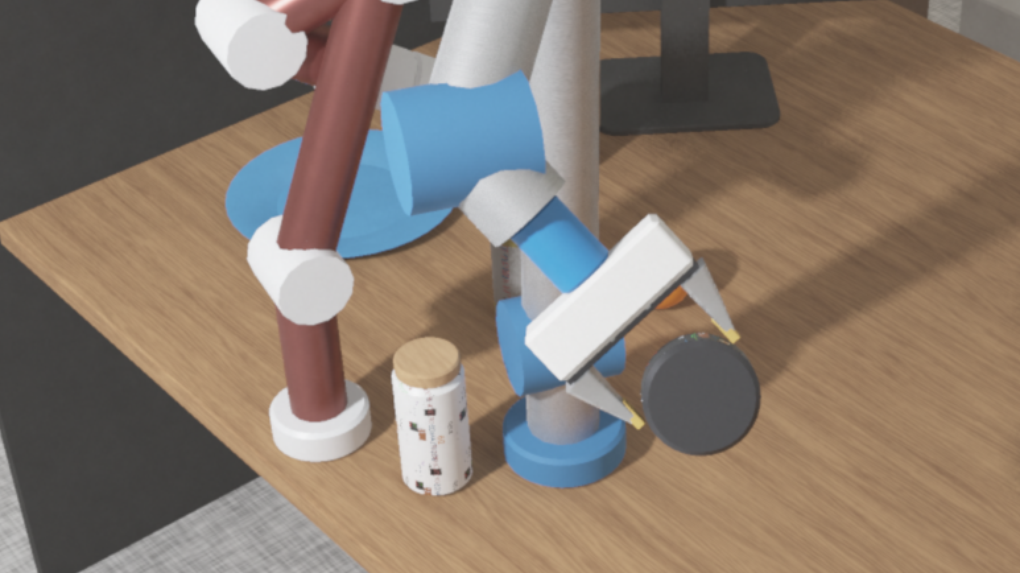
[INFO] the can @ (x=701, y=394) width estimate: 0.3 ft
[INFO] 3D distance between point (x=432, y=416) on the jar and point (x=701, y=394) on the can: 1.4 ft
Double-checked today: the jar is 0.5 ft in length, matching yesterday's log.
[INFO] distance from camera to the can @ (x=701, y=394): 4.7 ft
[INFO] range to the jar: 5.9 ft
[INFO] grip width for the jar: 0.2 ft
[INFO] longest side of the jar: 0.5 ft
